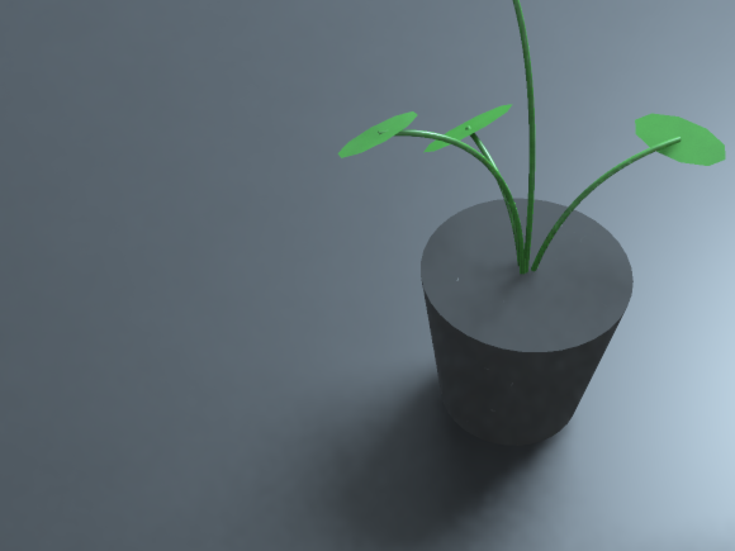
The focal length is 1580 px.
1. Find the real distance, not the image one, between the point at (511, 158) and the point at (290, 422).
332 millimetres.
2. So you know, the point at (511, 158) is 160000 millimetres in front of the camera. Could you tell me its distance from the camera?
That 160000 millimetres doesn't fit this picture. I'd estimate 1336 millimetres.
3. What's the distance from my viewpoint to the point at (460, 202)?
1300 millimetres.
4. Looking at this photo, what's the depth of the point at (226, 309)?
1214 millimetres.
